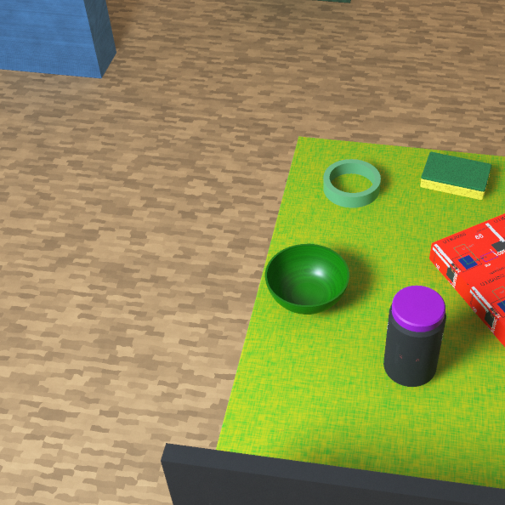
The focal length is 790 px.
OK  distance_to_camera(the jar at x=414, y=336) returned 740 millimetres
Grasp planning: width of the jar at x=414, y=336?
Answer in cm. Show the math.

Distance ≈ 74.0 cm (given)
Opposite edges: (387, 333), (441, 339)
Apparent size = √((441 - 387)² + (339 - 333)²) = 54 px
Physical size = distance × apparent size / focal length = 74.0 × 54 / 790 = 5.1 cm
